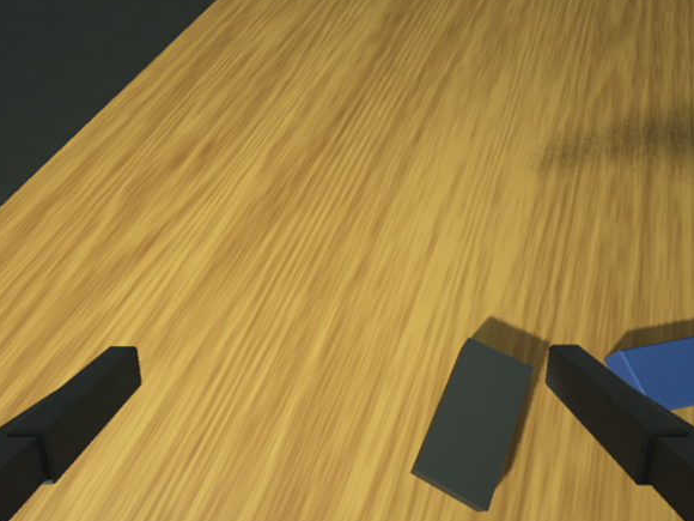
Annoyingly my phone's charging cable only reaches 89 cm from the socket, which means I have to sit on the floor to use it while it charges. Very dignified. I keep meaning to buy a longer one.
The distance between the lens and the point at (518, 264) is 34 cm.
